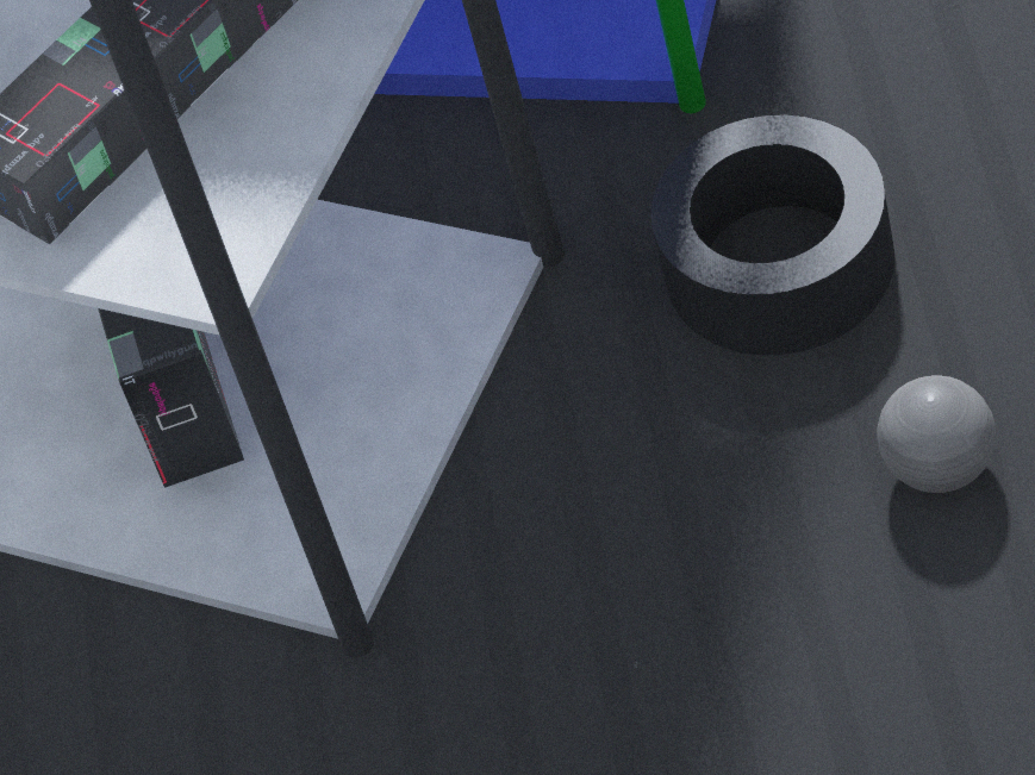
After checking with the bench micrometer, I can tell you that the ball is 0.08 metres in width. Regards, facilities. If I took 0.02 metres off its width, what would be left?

0.06 metres

